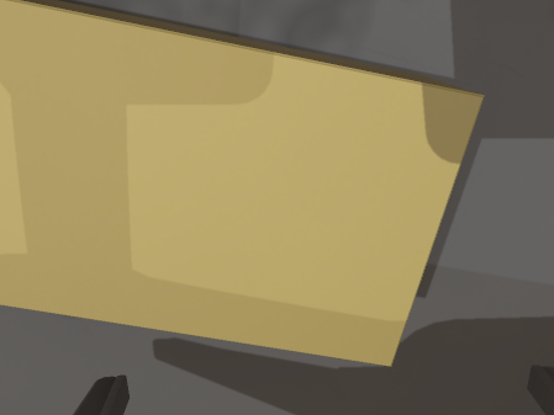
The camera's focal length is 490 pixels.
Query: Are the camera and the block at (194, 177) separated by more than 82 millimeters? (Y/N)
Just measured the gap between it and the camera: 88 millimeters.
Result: Y
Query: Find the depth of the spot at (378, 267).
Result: Around 95 millimeters
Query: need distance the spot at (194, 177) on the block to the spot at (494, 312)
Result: Around 100 millimeters
